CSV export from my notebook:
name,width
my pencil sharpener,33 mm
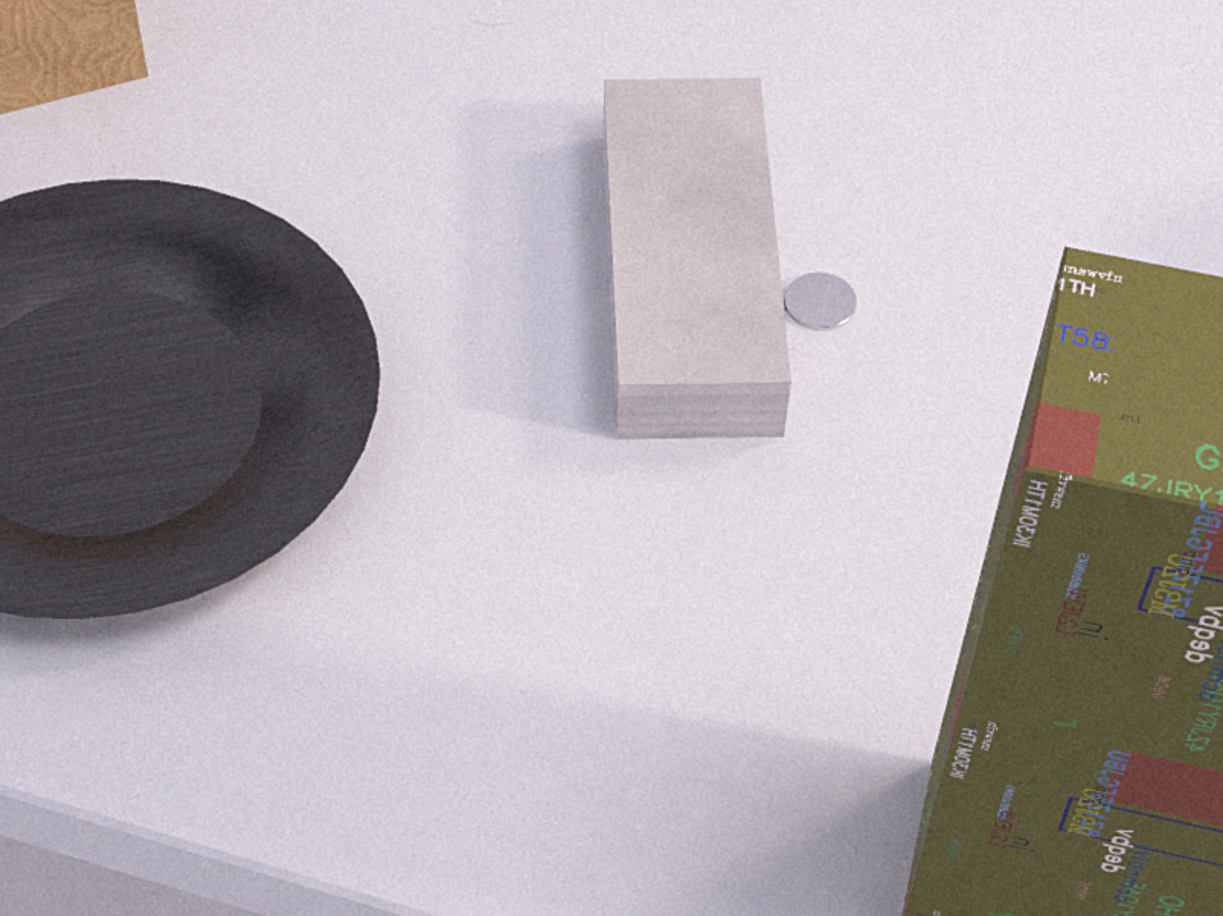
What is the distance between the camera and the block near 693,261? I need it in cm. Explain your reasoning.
Actual size ~ 5.2 cm
Opposite edges: (608, 262), (777, 254)
Size in pixels = sqrt((777 - 608)**2 + (262 - 254)**2) = 169 px
Focal length ~ 2430 px
Depth = focal length * actual size / size in pixels = 2430 * 5.2 / 169 = 74.8 cm
